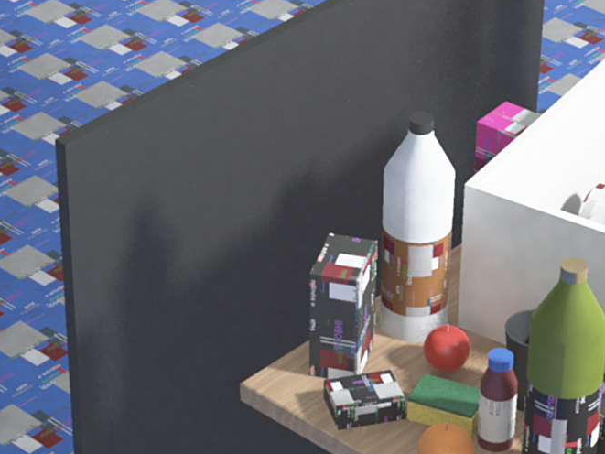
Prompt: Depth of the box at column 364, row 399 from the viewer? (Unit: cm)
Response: 298 centimeters.

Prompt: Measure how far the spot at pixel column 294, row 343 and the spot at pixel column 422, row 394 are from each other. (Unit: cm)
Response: 70 centimeters.

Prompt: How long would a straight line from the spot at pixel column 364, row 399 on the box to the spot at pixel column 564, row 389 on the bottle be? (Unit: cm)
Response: 31 centimeters.

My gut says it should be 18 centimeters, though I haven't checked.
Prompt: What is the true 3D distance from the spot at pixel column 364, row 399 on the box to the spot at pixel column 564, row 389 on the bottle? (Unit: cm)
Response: 31 centimeters.

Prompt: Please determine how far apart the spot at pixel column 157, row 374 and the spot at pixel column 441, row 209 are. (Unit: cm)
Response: 60 centimeters.

